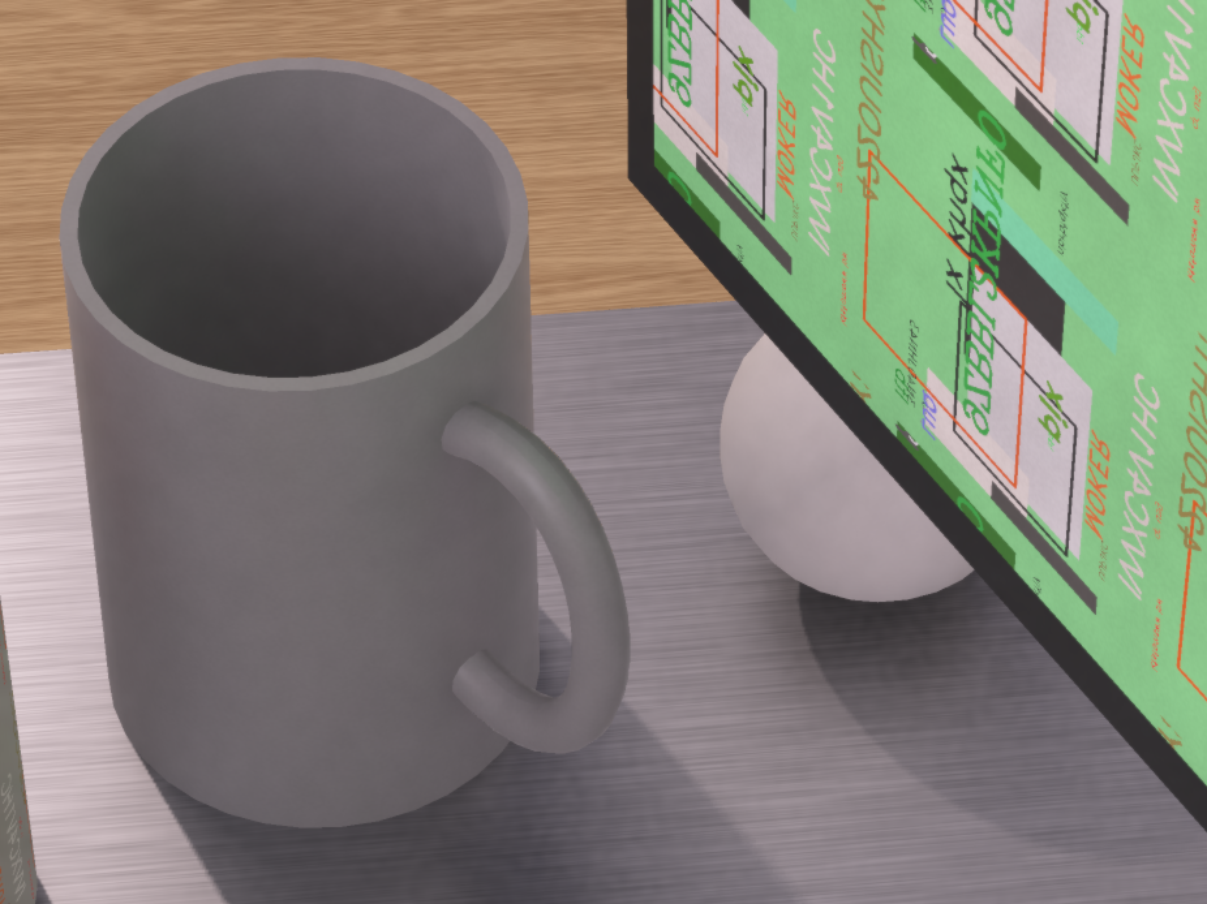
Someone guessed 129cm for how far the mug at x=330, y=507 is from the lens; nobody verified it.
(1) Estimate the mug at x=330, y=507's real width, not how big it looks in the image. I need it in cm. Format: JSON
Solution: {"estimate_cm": 7.9}
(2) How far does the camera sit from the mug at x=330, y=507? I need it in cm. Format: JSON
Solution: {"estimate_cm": 98.9}
